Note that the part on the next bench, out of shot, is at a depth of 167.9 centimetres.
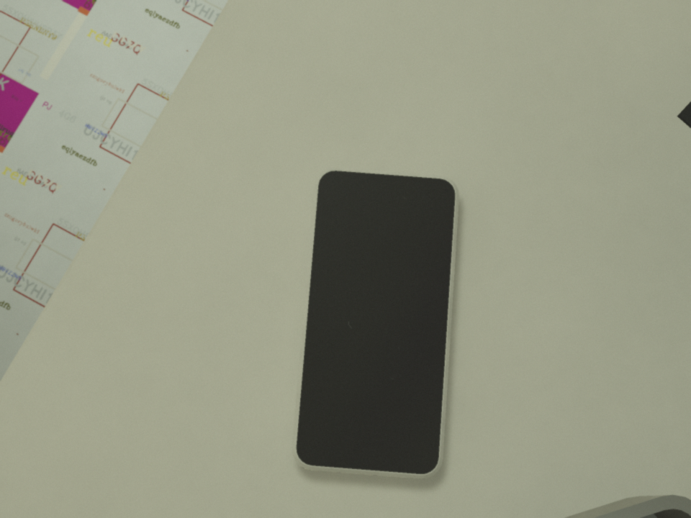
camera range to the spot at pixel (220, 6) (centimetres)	134.3
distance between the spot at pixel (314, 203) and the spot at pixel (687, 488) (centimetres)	22
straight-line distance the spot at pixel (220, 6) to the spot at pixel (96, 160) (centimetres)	20.9
